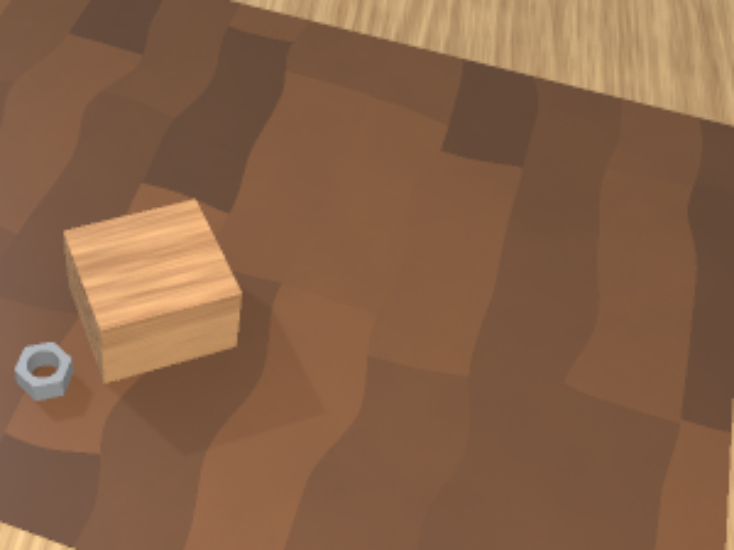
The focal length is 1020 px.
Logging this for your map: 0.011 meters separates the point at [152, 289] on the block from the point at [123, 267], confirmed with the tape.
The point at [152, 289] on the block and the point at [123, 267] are 0.011 meters apart.
